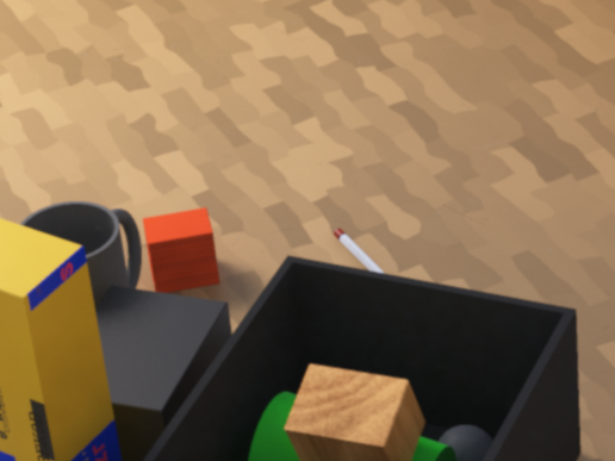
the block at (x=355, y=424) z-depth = 1.54 metres
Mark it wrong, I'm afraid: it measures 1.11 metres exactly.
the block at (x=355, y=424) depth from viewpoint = 1.11 metres
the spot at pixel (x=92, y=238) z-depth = 1.29 metres
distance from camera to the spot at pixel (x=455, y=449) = 1.18 metres
